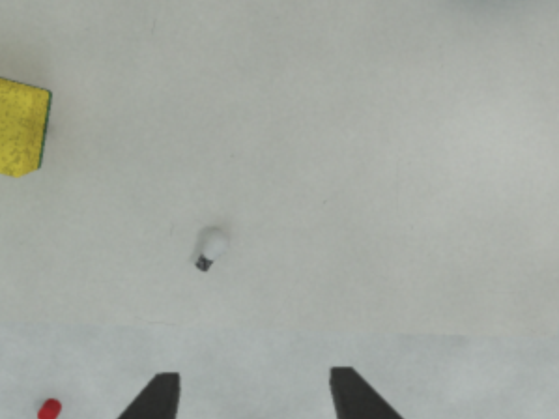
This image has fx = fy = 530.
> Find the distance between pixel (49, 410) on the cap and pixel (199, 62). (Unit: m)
0.31 meters or so.
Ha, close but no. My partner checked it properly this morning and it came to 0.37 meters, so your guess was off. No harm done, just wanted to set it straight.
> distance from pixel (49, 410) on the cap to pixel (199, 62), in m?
I'll go with the given 0.37 meters.
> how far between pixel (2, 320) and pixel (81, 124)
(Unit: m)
Straight line: 0.213 meters.
